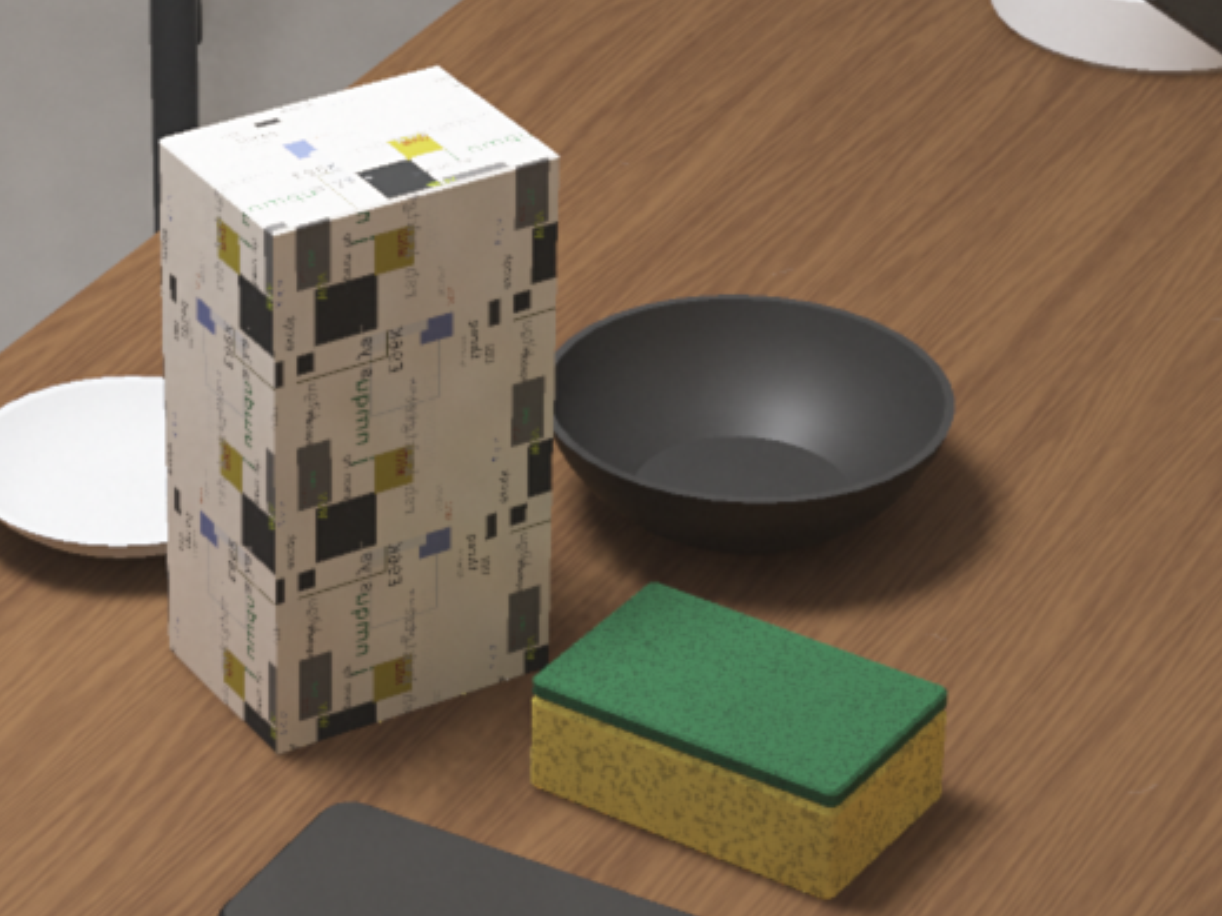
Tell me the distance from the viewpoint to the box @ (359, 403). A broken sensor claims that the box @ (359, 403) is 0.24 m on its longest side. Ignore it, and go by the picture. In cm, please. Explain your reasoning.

Actual size: about 18.7 cm
Endpoints: (357, 87), (370, 723)
Size in pixels = sqrt((370 - 357)^2 + (723 - 87)^2) = 636 px
Focal length: about 5050 px
Distance from the camera = focal length * actual size / size in pixels = 5050 * 18.7 / 636 = 148.5 cm
